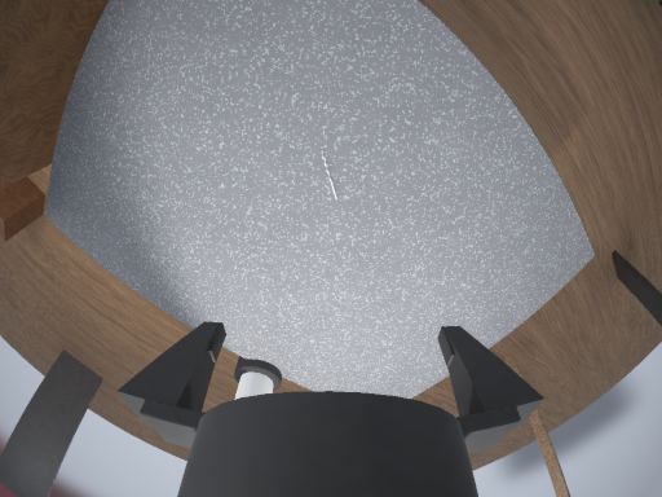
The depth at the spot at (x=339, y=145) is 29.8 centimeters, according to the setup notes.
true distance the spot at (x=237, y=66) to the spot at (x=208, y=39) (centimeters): 4.9
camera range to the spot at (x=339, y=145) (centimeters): 29.8
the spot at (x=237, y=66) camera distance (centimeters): 25.3
